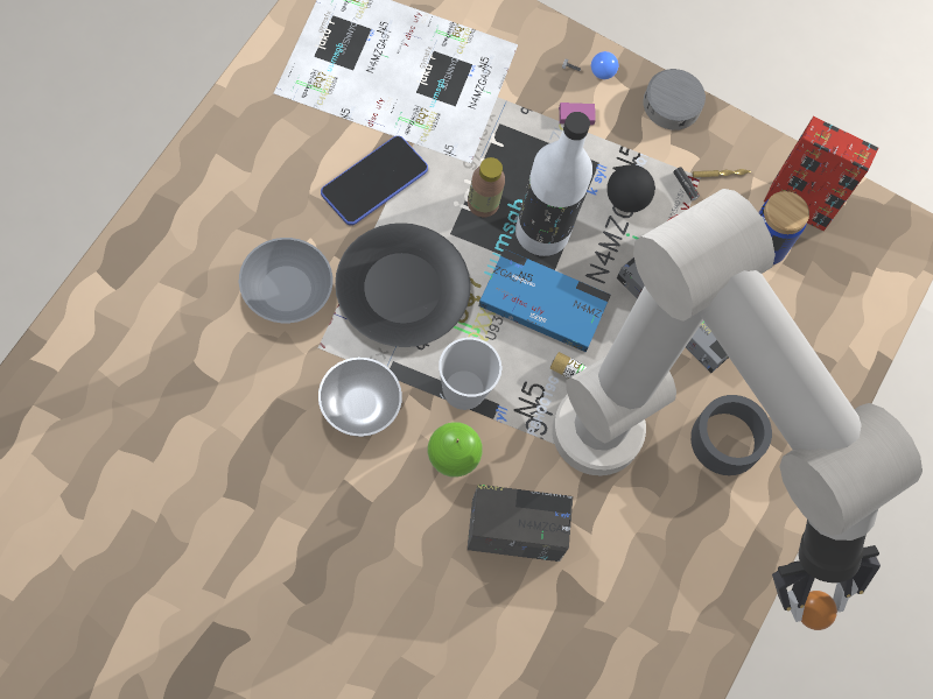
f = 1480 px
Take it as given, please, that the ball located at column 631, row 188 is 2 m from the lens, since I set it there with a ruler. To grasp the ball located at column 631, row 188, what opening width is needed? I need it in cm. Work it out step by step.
Distance from the camera = 200.0 cm (your figure)
Edge pixels: (611, 201), (649, 176)
Span in pixels = √((649 - 611)² + (201 - 176)²) = 45 px
True span = distance from the camera · span in pixels / focal length = 200.0 · 45 / 1480 = 6.1 cm
